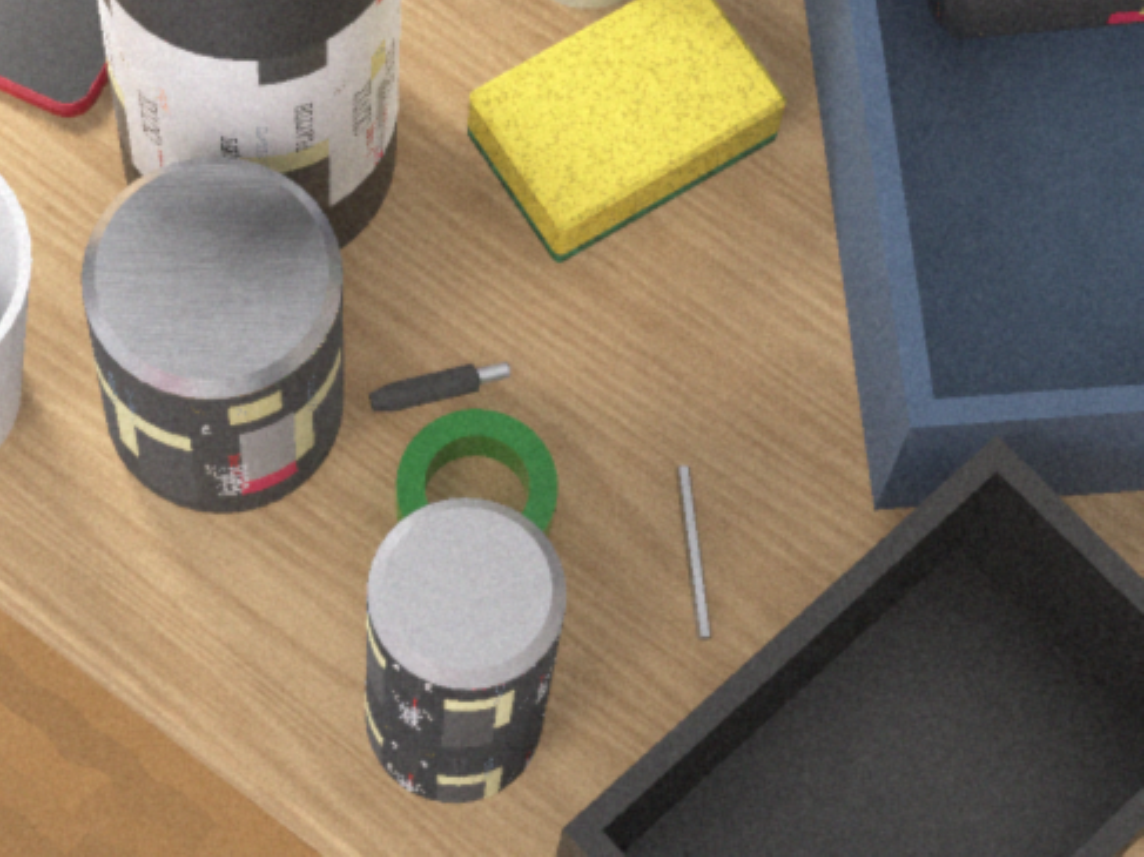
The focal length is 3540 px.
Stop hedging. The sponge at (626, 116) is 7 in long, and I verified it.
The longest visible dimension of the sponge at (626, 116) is 7 in.
